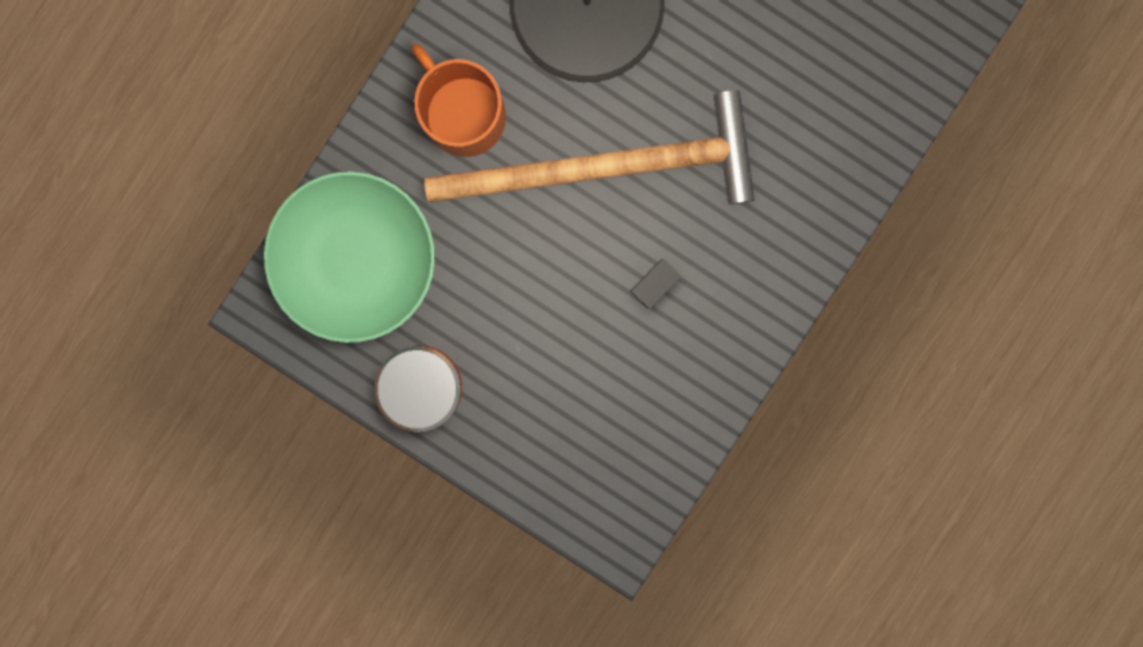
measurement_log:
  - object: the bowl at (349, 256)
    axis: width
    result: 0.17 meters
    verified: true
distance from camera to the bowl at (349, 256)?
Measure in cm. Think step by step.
True span = 17.0 cm, as given
Opposite edges: (264, 257), (433, 257)
Apparent span = 433 − 264 = 169 px
Focal length ≈ 1330 px
Depth = focal length × true span ÷ apparent span = 1330 × 17.0 ÷ 169 = 133.8 cm
